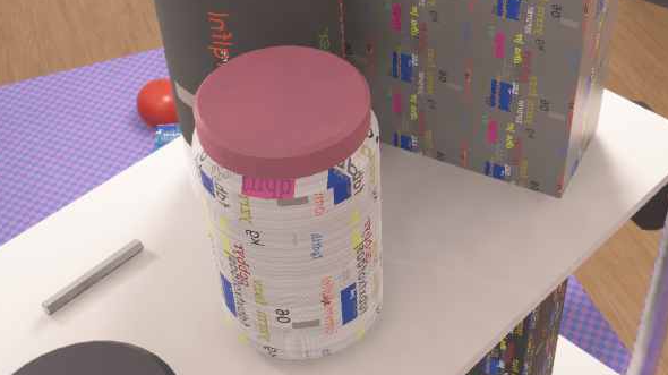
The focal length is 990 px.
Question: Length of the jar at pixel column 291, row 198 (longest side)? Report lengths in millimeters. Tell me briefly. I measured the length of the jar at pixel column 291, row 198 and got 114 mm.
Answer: You said it's 114 mm.

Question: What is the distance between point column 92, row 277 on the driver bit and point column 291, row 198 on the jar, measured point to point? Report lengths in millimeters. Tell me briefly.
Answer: Straight line: 129 mm.

